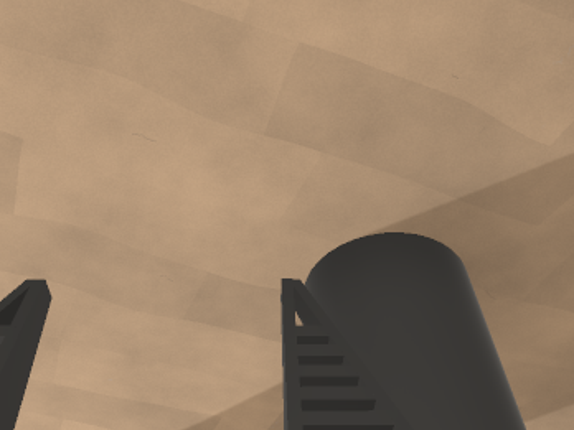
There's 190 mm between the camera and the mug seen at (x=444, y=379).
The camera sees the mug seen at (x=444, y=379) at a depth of 190 mm.
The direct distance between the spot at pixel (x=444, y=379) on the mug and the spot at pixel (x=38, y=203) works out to 169 mm.
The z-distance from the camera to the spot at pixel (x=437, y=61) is 193 mm.
